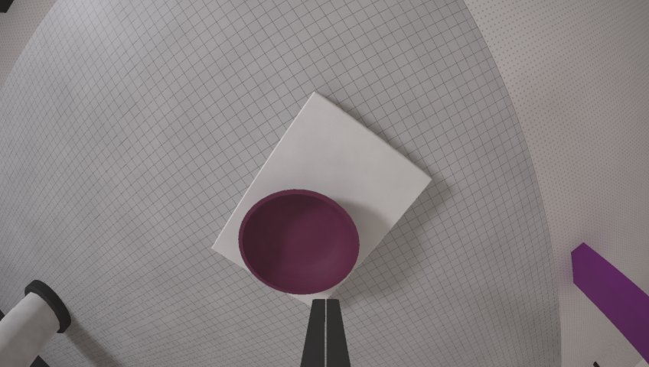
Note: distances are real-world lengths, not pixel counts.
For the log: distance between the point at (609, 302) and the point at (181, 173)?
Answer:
1823 millimetres
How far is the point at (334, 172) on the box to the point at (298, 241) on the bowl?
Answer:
61 millimetres
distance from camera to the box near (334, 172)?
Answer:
218 millimetres
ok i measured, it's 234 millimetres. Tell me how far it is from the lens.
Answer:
234 millimetres
